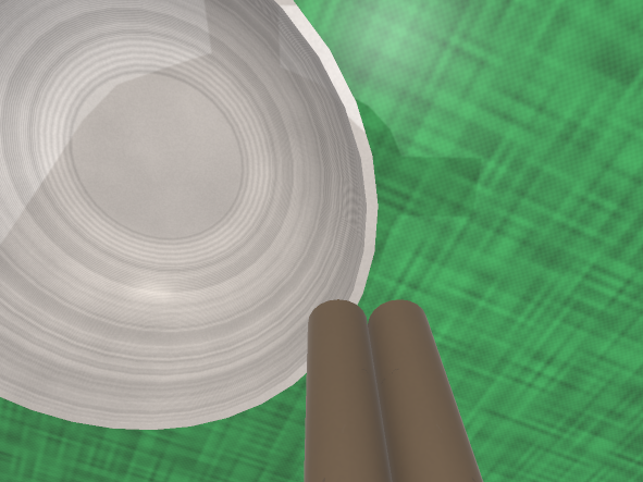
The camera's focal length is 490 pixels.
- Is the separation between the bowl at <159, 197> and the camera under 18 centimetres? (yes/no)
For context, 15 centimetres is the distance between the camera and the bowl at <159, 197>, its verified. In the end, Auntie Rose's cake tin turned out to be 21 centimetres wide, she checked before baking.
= yes
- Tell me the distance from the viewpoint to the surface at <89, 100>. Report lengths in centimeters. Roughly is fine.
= 14
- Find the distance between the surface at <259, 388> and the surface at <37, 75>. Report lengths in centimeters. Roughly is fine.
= 10
